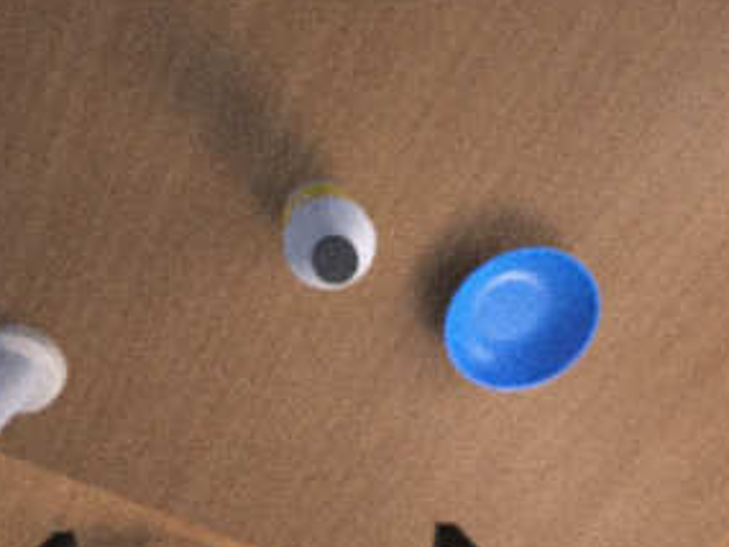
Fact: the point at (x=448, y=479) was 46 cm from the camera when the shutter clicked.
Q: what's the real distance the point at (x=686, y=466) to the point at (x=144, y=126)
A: Around 55.4 cm
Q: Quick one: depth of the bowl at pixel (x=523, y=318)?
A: Around 41.8 cm
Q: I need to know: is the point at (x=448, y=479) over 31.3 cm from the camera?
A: Yes
